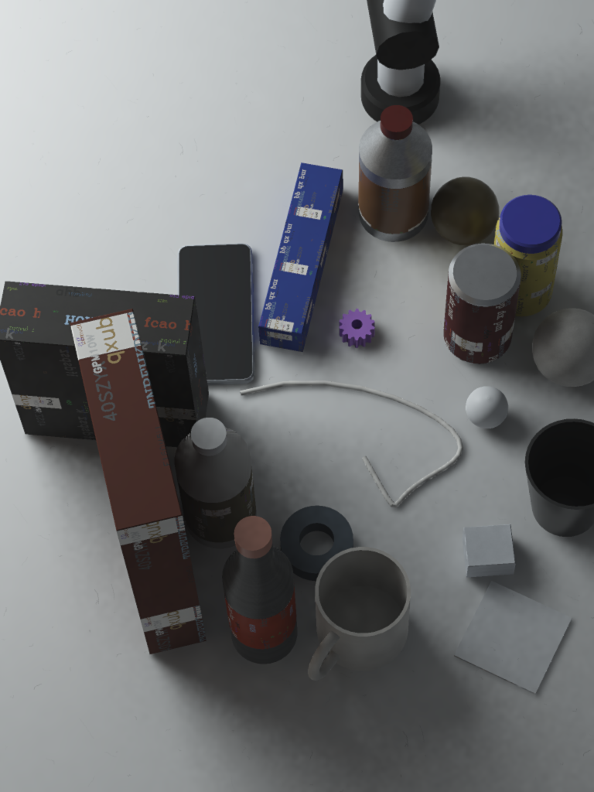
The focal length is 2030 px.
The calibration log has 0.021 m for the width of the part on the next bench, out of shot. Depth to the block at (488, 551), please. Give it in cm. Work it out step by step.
Actual size ≈ 4.4 cm
Edges: (464, 552), (512, 549)
Size in the image = √((512 − 464)² + (552 − 549)²) = 48 px
Distance from the camera = focal length × actual size ÷ size in the image = 2030 × 4.4 ÷ 48 = 186.1 cm
